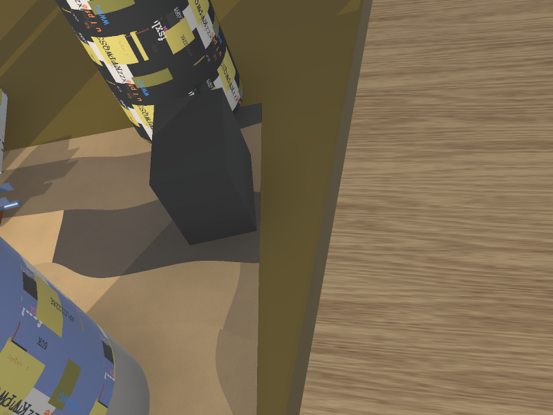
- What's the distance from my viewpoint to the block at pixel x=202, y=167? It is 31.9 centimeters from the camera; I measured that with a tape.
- 31.9 centimeters
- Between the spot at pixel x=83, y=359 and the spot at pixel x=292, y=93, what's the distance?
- approximately 24.3 centimeters
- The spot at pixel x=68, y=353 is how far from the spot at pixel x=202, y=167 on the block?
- approximately 11.8 centimeters
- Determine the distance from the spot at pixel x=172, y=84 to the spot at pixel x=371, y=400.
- approximately 78.3 centimeters
